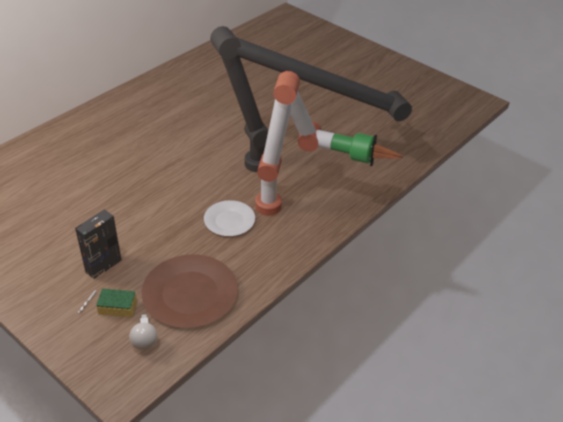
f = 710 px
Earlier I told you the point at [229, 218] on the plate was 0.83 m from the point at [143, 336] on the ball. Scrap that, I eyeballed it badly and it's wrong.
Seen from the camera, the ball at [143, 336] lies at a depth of 1.69 m.
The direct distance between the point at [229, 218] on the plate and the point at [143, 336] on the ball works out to 0.5 m.
